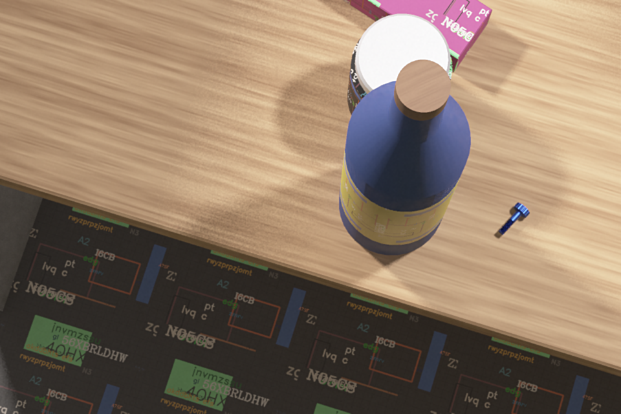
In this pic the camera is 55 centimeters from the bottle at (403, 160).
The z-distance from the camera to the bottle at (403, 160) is 55 centimeters.
